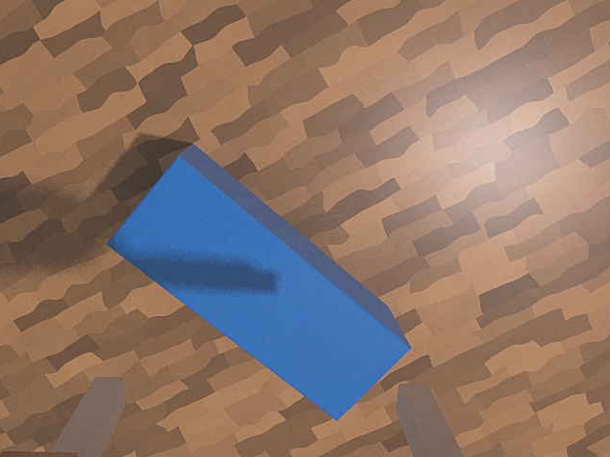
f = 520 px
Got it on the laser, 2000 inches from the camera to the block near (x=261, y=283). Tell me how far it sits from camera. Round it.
2000 inches can't be right. It looks like about 10 inches.
